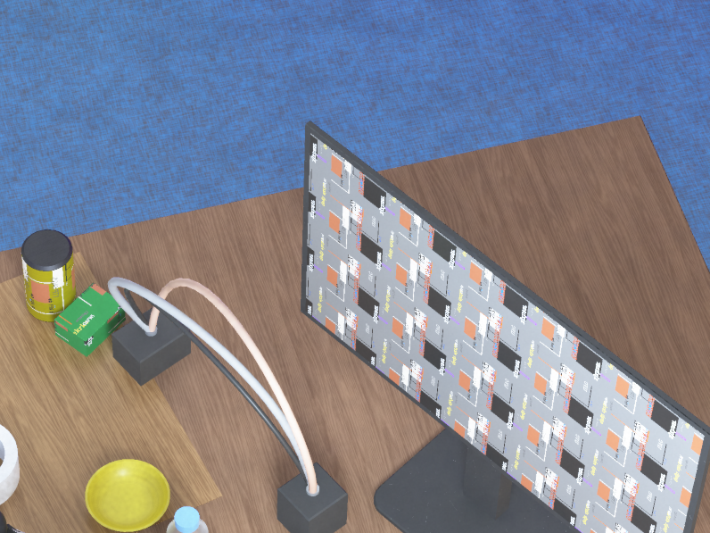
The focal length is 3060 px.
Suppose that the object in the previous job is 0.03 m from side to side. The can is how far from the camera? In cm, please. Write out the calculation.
Physical span ≈ 6.5 cm
Opposite edges: (24, 277), (74, 273)
Span in the image = √((74 - 24)² + (277 - 273)²) = 50 px
Distance = focal length × physical span / span in the image = 3060 × 6.5 / 50 = 397.8 cm
